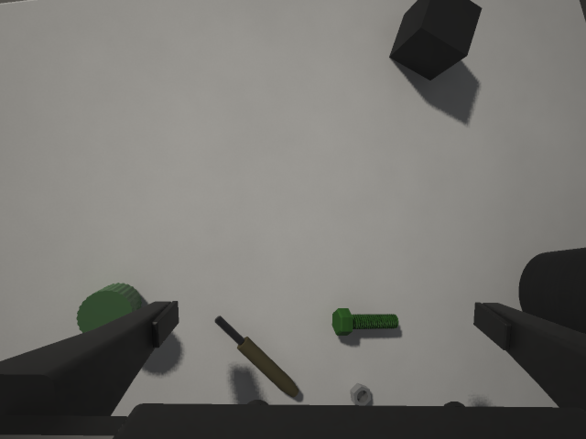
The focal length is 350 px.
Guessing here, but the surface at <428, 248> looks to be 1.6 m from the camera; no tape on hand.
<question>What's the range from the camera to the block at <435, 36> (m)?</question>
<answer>0.184</answer>
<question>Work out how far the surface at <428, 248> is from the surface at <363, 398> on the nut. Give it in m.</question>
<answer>0.093</answer>
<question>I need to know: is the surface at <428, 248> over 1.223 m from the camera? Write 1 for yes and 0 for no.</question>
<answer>0</answer>
